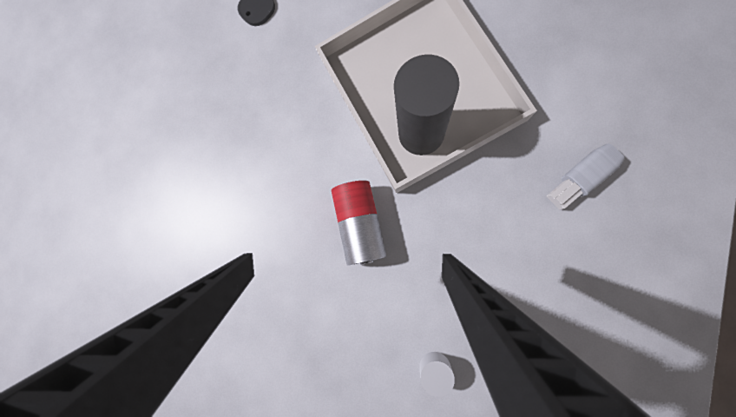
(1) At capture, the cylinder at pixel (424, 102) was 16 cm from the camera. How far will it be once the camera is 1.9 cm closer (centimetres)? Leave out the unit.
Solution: 14.1
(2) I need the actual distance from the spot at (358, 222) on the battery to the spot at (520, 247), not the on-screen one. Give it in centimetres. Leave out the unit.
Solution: 10.8
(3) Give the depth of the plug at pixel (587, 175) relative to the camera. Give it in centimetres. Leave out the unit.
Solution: 20.2
